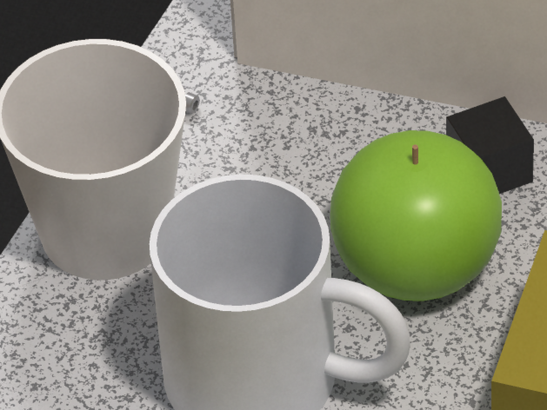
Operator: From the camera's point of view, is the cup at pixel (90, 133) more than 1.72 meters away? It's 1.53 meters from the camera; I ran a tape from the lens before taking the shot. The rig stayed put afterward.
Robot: no
